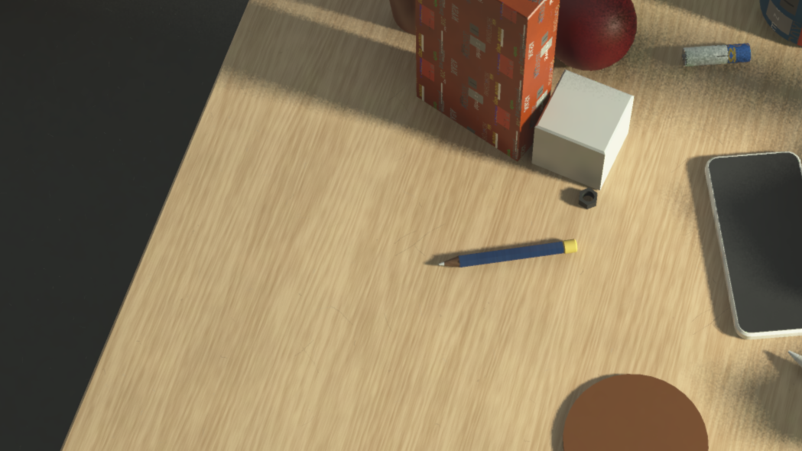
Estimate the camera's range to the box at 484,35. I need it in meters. The box at 484,35 sits about 1.34 m away.
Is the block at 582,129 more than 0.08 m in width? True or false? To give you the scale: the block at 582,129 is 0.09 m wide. true
